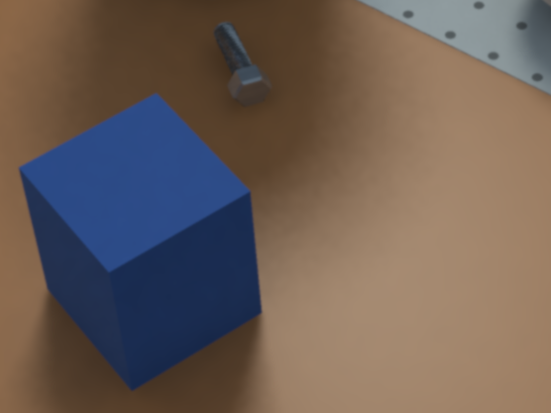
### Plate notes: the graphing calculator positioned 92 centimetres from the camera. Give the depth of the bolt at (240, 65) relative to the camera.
Depth: 50 centimetres.

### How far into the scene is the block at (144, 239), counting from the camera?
I'd say 41.6 centimetres.

